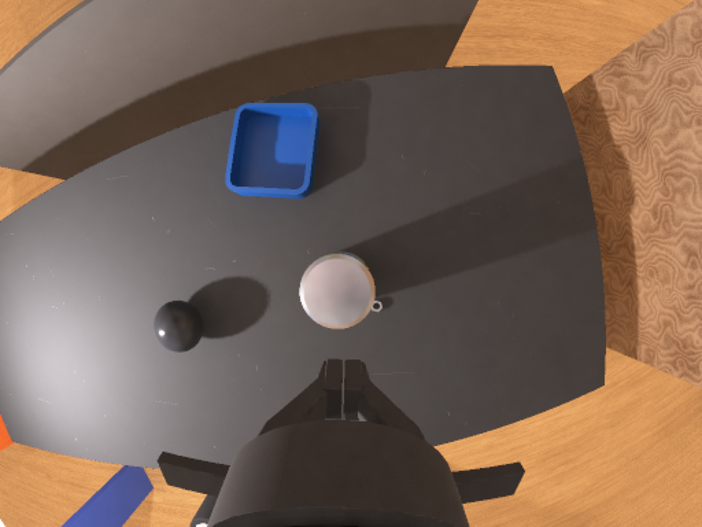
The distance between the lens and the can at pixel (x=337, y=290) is 0.28 metres.
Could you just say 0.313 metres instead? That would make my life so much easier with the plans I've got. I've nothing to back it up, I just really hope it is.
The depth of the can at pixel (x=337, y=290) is 0.28 metres.
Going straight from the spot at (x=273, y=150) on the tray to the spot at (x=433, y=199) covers 0.211 metres.
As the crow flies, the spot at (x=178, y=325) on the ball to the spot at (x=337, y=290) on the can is 0.209 metres.
